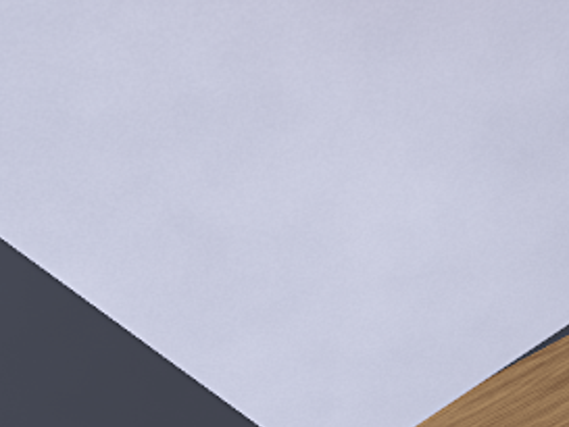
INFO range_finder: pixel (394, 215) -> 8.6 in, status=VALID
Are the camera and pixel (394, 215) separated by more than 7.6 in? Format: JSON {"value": true}
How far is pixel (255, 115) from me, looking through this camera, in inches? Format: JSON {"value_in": 7.6}
